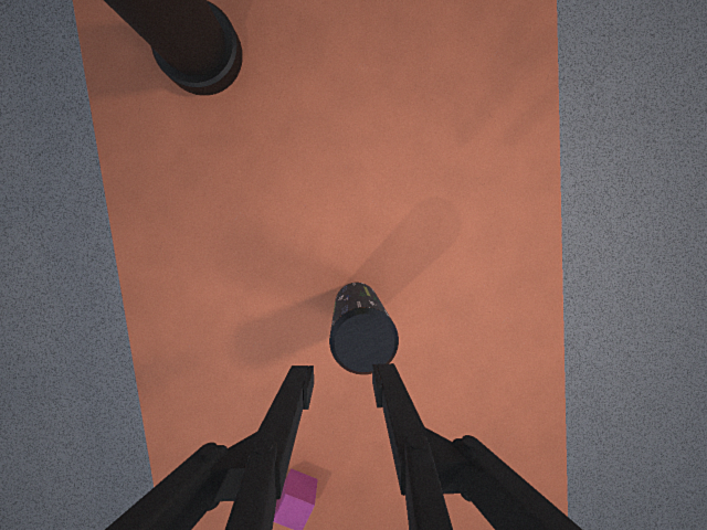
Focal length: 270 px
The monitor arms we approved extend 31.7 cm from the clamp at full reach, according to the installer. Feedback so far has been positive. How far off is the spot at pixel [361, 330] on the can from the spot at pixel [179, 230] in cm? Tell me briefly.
Approximately 25.9 cm.
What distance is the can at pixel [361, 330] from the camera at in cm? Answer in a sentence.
The camera is 20.2 cm from the can at pixel [361, 330].
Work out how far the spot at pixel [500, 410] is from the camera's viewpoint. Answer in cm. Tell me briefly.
Maybe 35.5 cm.
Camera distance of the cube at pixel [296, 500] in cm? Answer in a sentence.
I'd say 31.5 cm.
